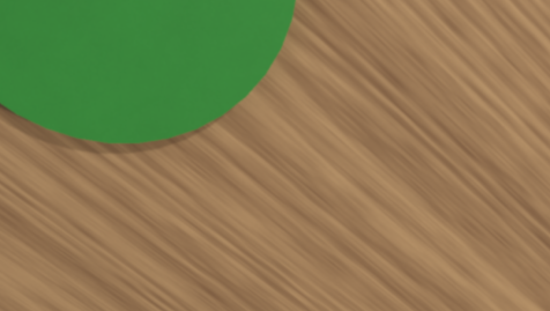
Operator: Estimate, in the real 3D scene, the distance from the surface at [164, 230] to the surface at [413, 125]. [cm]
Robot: 7.6 cm.
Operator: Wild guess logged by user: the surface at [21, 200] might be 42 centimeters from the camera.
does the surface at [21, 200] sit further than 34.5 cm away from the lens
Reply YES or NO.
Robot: NO.
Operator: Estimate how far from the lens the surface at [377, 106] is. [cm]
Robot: 19.4 cm.
